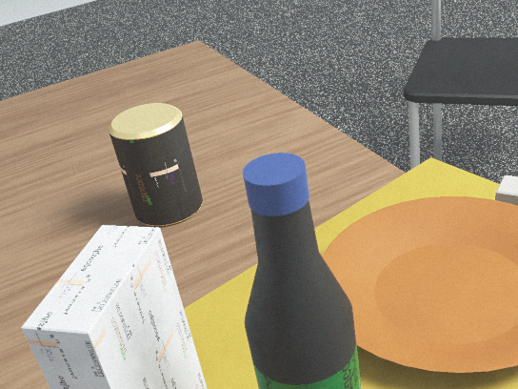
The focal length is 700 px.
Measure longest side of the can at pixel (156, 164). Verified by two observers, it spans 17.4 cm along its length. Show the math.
Real size = 17.4 cm (given)
So the length is 17.4 cm.
